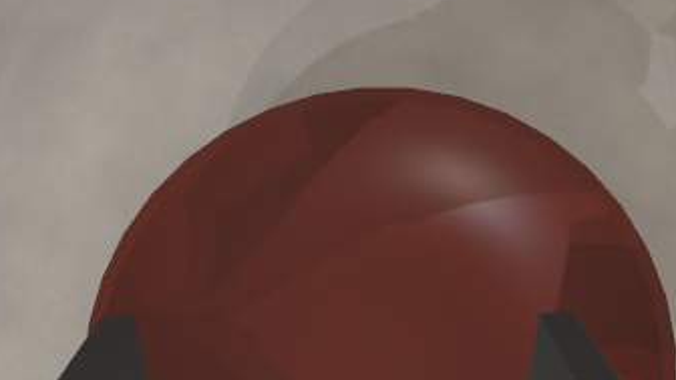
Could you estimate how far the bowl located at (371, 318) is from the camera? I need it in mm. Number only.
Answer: 130
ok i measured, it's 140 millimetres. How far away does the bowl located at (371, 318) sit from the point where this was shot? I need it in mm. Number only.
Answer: 140
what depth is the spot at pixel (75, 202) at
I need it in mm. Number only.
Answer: 162
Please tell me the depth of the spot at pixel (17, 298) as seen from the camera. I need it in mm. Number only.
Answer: 155
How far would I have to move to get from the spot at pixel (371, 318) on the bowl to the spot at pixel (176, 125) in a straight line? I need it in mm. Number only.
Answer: 76
